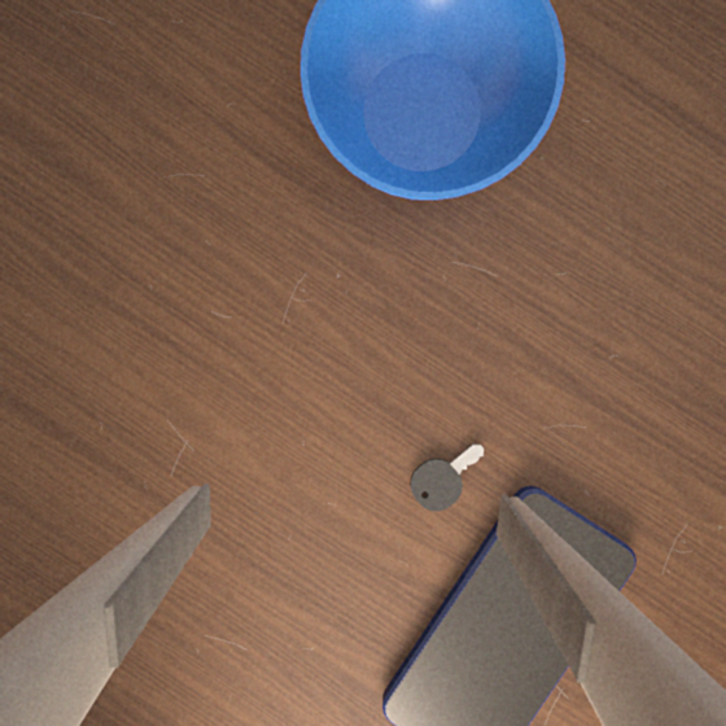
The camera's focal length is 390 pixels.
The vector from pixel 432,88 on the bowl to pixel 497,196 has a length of 2.6 inches.
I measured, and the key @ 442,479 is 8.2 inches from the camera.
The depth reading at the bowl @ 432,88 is 8 inches.
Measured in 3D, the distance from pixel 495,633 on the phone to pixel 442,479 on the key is 3.3 inches.
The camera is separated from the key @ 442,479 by 8.2 inches.
